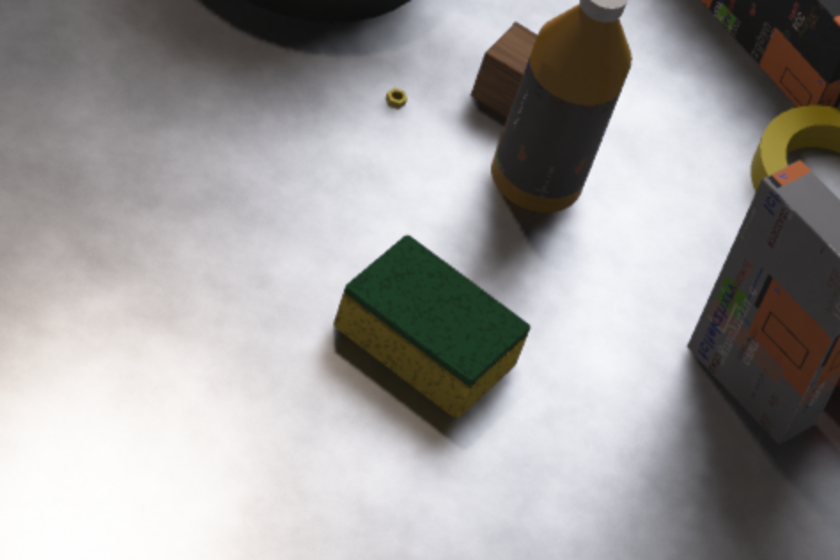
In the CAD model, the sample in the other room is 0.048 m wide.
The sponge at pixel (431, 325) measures 0.08 m across.
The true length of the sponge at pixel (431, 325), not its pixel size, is 0.11 m.
